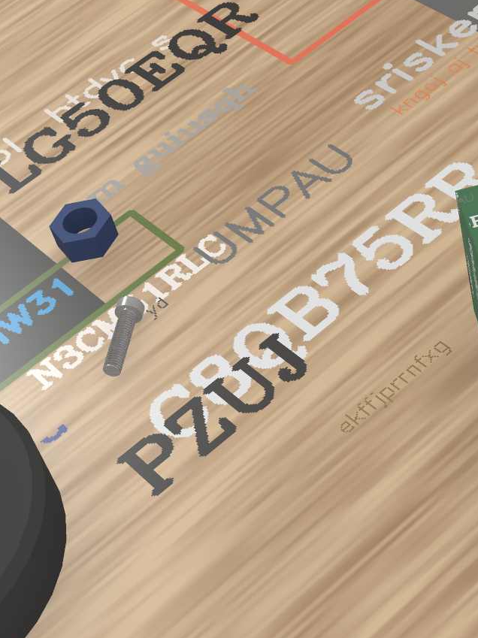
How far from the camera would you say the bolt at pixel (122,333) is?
roughly 66.4 cm
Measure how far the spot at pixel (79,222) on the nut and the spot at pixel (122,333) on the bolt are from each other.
roughly 8.2 cm
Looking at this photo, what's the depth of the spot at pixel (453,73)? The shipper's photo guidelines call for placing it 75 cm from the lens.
roughly 74.4 cm
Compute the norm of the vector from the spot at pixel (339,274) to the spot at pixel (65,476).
roughly 14.7 cm
